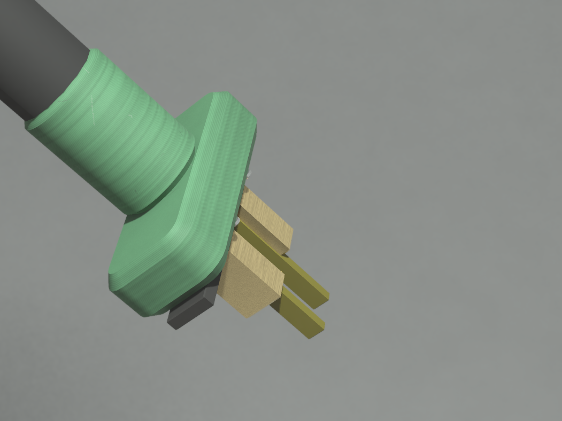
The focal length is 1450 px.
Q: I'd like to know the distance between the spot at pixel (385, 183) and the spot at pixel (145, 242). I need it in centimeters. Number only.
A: 165.9
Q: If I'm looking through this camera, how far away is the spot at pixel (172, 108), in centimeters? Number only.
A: 227.6
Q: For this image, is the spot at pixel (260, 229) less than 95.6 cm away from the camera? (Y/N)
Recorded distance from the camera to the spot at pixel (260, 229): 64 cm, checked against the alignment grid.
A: Y
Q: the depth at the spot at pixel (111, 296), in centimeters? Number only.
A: 205.6
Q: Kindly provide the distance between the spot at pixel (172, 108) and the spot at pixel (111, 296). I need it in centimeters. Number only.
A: 36
